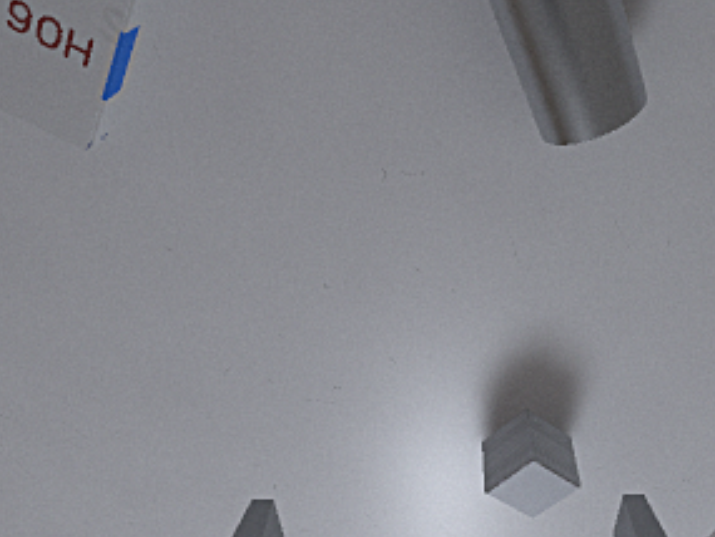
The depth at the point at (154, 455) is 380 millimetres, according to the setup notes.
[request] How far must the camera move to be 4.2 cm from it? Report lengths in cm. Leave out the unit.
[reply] 33.8
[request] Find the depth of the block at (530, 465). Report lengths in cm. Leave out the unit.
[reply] 29.9
